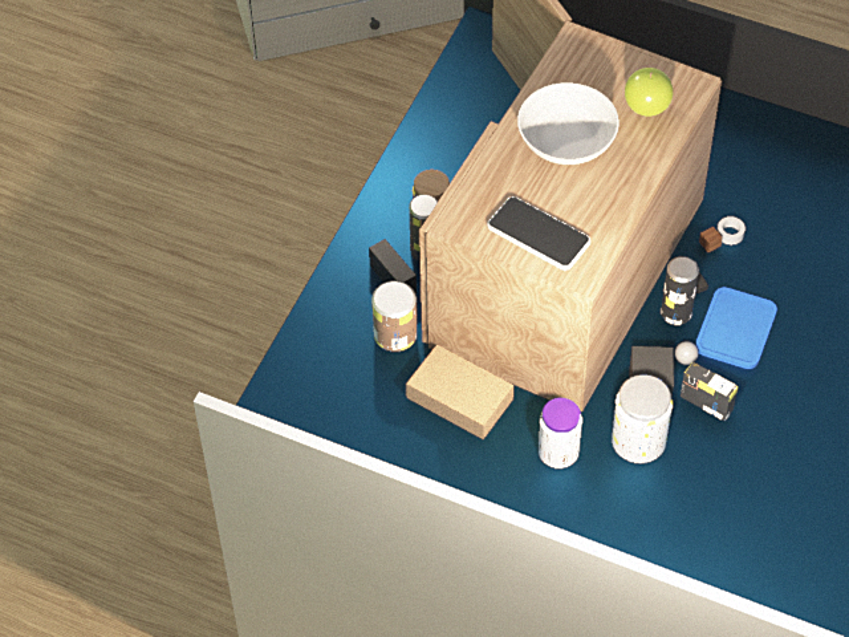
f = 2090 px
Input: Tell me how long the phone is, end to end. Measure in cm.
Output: 16
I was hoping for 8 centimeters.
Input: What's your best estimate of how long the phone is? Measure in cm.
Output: 16
